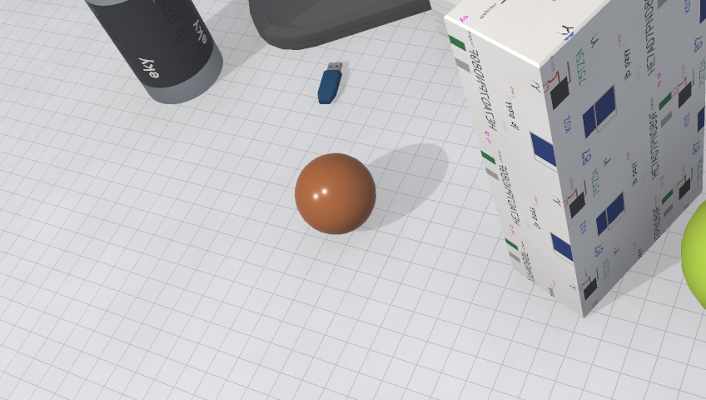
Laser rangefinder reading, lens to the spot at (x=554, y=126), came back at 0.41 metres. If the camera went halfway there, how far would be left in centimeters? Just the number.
20.5

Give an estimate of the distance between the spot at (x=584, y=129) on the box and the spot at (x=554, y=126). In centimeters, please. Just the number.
2.7

